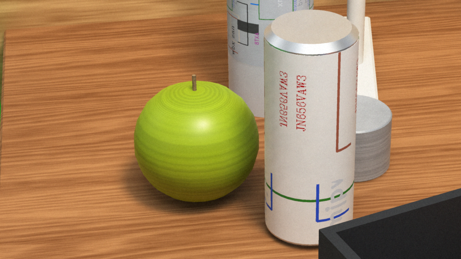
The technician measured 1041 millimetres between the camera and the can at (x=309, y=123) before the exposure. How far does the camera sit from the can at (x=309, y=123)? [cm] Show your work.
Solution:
Distance from the camera = 104.1 cm (given)
So the depth is 104.1 cm.
